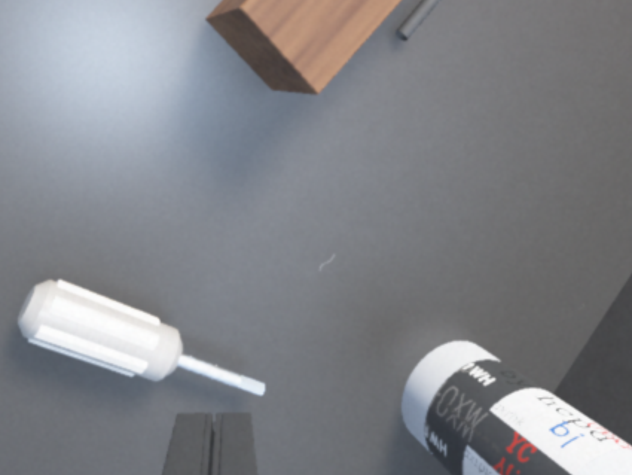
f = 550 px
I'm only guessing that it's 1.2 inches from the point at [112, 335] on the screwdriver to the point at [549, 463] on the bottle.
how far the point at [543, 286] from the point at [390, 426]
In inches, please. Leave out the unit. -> 3.4
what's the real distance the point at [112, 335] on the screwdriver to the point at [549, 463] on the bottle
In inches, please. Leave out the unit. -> 5.2
